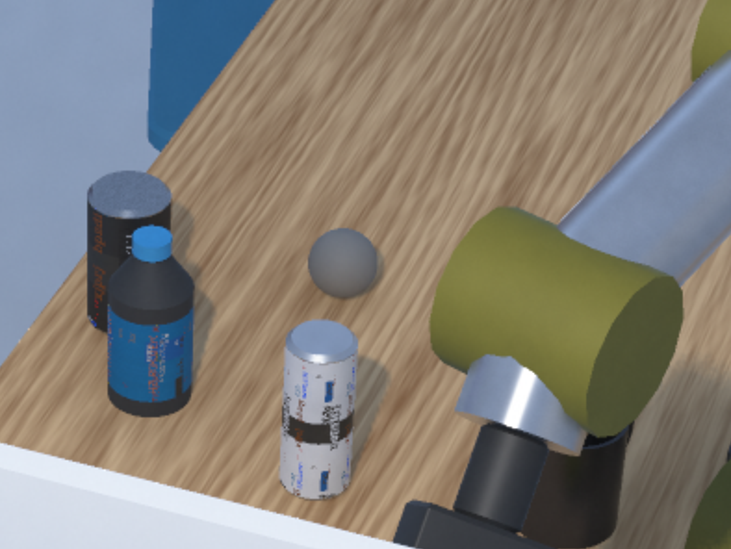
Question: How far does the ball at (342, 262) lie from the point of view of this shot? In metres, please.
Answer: 2.61

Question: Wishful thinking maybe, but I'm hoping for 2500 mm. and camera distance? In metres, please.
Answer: 2.61

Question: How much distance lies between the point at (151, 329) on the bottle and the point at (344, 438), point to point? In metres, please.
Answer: 0.18

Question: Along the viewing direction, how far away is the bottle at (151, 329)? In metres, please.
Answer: 2.45

